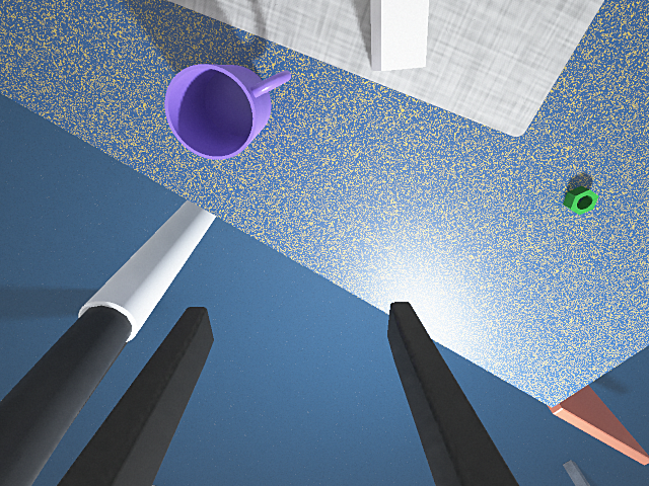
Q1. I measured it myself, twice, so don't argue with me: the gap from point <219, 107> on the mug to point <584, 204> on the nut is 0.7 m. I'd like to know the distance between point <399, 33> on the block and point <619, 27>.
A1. A string stretched from point <399, 33> on the block to point <619, 27> would measure 0.374 m.

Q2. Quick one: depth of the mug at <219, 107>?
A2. The depth at the mug at <219, 107> is 0.548 m.

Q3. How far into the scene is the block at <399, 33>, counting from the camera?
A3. Measured from the camera, the block at <399, 33> is 0.428 m away.

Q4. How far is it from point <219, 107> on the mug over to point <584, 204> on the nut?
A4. The vector from point <219, 107> on the mug to point <584, 204> on the nut has a length of 0.7 m.

